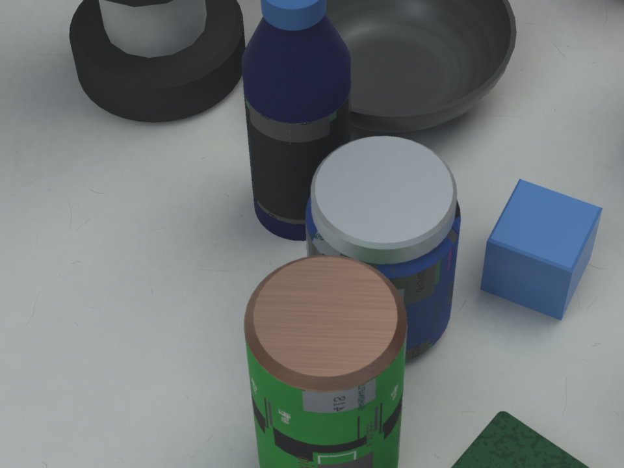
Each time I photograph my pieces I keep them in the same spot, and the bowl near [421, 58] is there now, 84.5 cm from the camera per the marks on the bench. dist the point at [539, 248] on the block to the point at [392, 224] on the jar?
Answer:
about 10.3 cm
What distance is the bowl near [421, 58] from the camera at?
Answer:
84.5 cm
